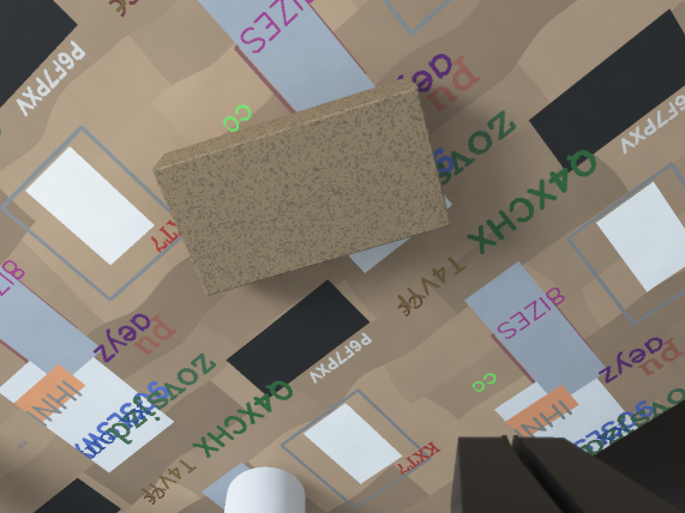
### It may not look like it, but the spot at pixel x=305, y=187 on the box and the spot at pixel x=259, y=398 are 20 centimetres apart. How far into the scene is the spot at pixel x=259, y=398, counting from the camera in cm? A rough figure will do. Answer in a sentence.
That's 52 centimetres.

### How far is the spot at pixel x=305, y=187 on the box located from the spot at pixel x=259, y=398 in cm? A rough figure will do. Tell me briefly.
Using the given value, 20 centimetres.

